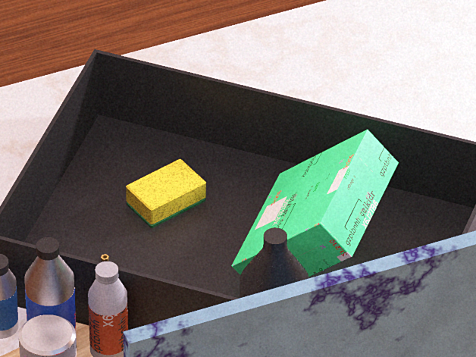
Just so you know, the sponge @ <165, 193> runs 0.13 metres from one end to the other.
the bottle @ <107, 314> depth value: 5.7 metres.
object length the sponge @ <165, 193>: 0.13 metres.
